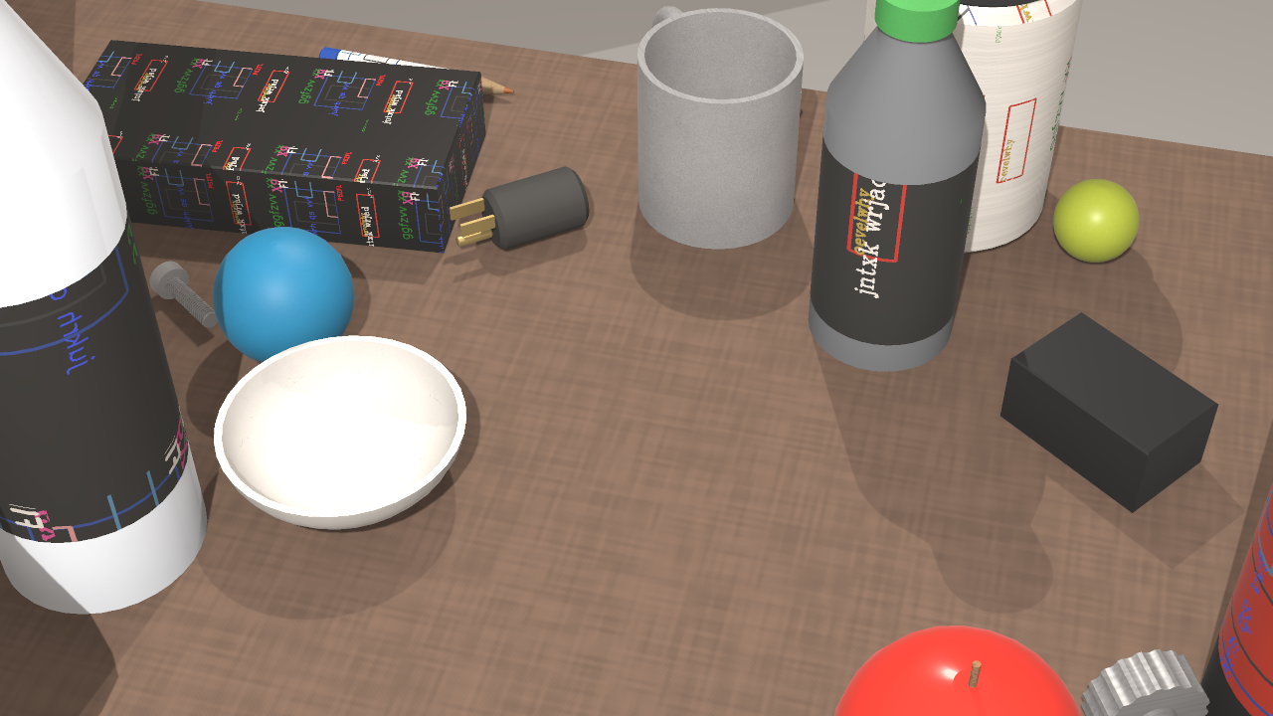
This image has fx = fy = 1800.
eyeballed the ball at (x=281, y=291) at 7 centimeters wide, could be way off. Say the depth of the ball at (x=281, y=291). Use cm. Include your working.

True size ≈ 5.5 cm
Edge pixels: (215, 311), (347, 267)
Size in pixels = √((347 - 215)² + (311 - 267)²) = 139 px
Distance = focal length × true size / size in pixels = 1800 × 5.5 / 139 = 71.2 cm
